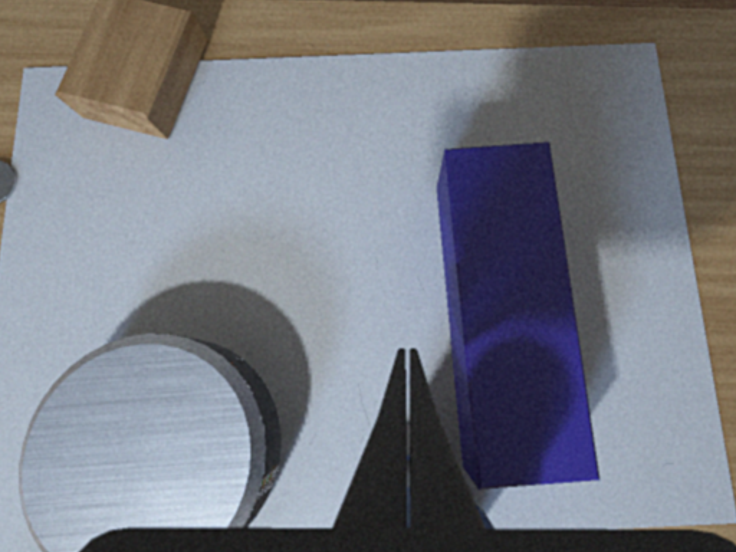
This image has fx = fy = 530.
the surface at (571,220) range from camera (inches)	9.1
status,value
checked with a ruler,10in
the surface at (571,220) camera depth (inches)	10
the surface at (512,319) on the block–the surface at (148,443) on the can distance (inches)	5.7
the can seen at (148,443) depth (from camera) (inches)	8.2
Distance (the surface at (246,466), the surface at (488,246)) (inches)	4.8
